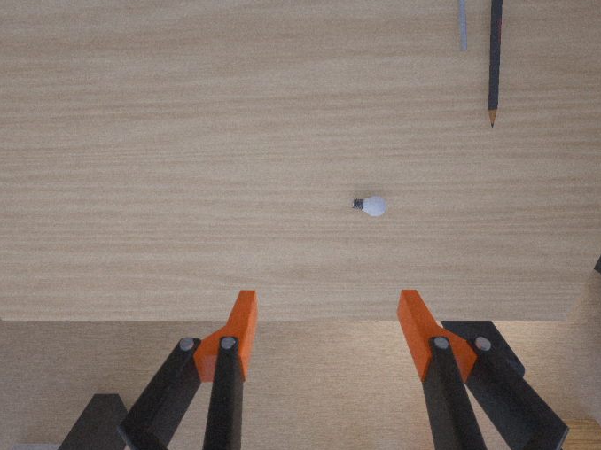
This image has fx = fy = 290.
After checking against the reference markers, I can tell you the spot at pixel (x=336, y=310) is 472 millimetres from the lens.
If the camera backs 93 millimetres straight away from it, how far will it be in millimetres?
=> 565 millimetres
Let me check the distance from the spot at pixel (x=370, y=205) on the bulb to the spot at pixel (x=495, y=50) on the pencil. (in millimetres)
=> about 197 millimetres
